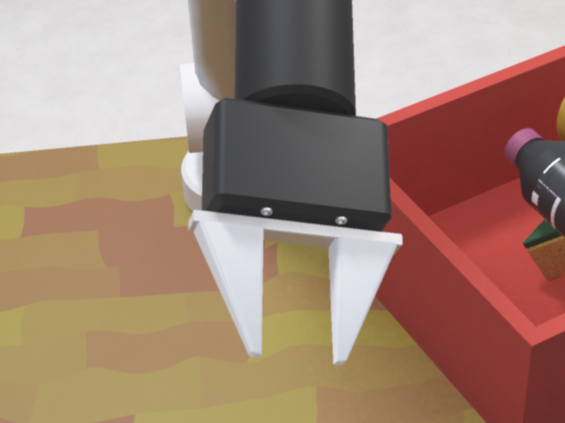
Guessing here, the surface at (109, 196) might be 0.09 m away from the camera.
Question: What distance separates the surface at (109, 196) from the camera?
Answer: around 1.232 m

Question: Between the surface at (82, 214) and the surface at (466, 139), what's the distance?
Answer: around 0.338 m

